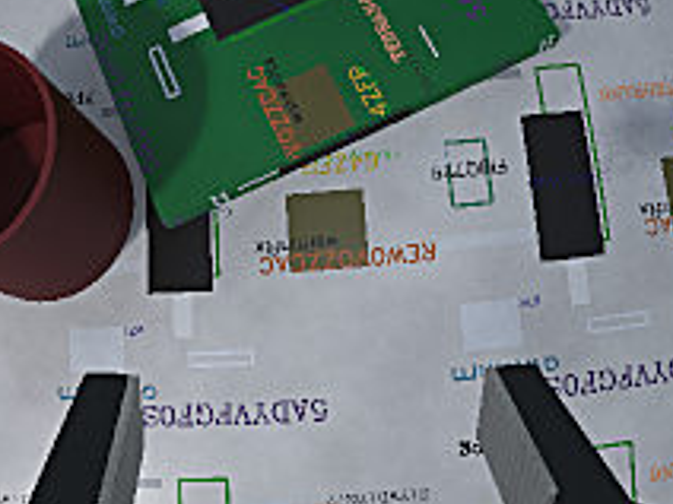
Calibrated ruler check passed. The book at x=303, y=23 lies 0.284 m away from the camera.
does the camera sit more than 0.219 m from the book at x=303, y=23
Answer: yes
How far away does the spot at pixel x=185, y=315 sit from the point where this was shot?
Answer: around 0.278 m
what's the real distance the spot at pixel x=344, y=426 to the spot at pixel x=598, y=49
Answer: around 0.168 m
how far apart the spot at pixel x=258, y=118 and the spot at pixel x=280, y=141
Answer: around 0.012 m
